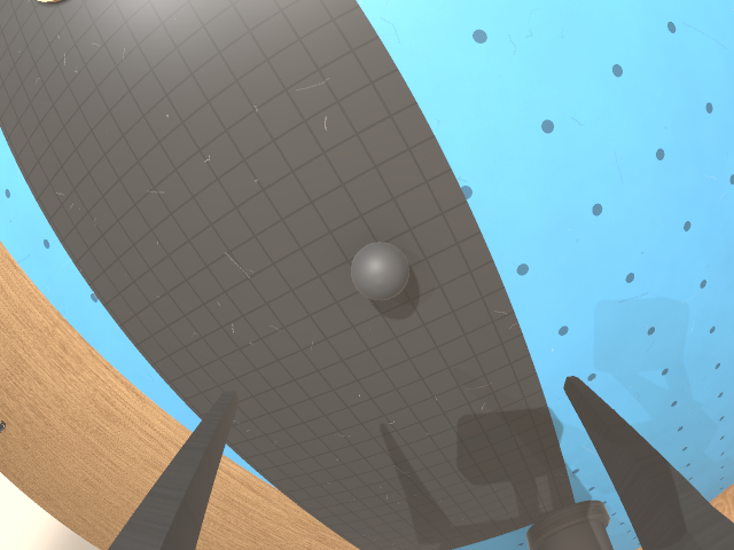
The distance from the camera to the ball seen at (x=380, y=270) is 15.2 cm.
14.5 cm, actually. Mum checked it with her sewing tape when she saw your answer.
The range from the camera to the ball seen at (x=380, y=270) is 14.5 cm.
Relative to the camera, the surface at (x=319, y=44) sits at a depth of 13 cm.
